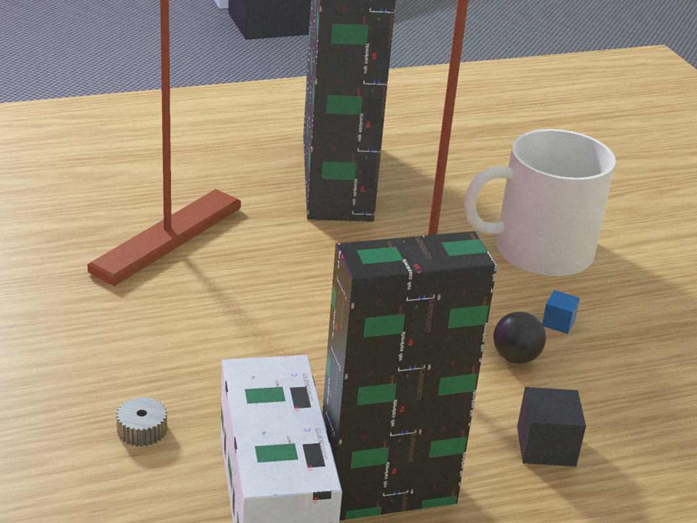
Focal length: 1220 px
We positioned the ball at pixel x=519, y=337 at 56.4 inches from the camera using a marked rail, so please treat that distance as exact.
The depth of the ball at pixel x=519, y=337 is 56.4 inches.
